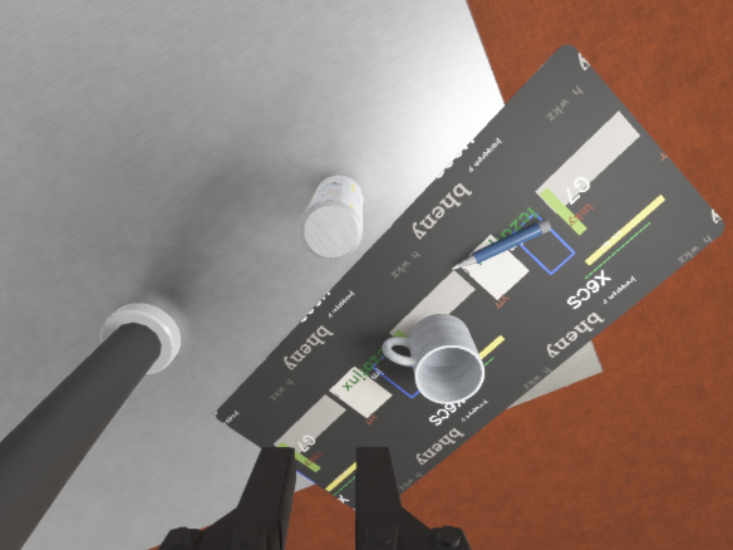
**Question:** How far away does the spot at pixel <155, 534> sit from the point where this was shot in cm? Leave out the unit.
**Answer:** 69.8

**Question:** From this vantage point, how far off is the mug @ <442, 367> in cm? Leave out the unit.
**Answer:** 58.1

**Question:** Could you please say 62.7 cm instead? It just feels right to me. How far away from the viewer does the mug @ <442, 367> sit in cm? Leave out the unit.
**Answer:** 58.1

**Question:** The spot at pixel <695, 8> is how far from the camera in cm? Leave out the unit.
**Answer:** 105.6

